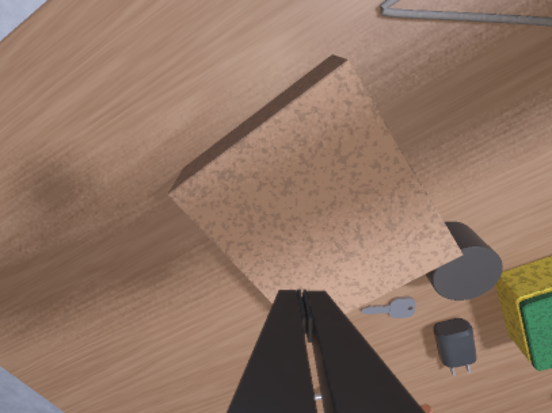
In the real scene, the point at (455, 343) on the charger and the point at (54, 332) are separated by 0.336 m, point to point.
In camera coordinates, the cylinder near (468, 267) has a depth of 0.225 m.
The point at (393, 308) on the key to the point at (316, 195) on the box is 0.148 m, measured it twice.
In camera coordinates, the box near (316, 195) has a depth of 0.188 m.
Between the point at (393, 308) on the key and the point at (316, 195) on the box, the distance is 0.148 m.
